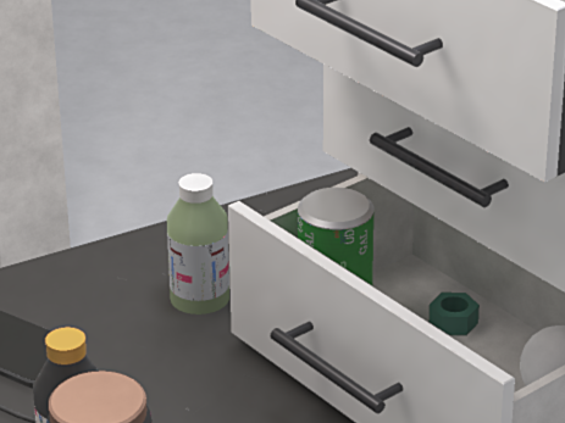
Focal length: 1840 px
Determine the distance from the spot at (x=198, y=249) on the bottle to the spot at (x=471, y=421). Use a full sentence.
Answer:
The 3D distance between the spot at (x=198, y=249) on the bottle and the spot at (x=471, y=421) comes to 0.35 metres.
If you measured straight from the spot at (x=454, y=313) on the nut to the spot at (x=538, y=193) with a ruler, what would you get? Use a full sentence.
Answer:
Going straight from the spot at (x=454, y=313) on the nut to the spot at (x=538, y=193) covers 0.24 metres.
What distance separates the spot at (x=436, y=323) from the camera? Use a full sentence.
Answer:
Seen from the camera, the spot at (x=436, y=323) lies at a depth of 1.63 metres.
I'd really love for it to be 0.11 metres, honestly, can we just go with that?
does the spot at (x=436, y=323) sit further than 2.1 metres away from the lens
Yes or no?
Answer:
No
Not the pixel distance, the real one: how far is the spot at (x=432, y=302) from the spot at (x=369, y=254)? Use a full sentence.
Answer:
A string stretched from the spot at (x=432, y=302) to the spot at (x=369, y=254) would measure 0.09 metres.
